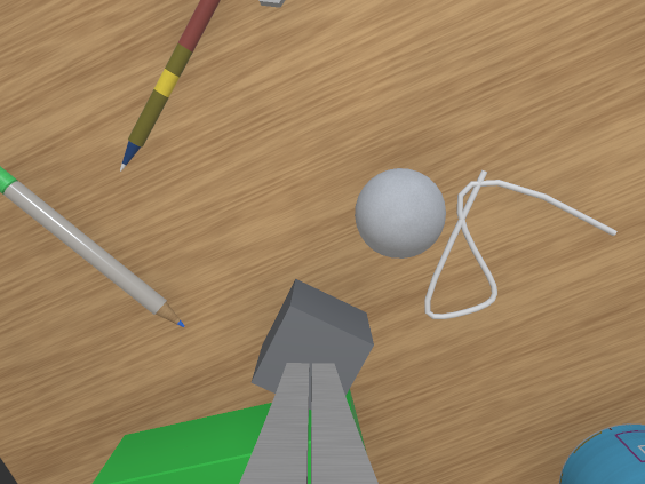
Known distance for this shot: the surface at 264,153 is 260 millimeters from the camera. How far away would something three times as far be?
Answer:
780 millimeters.
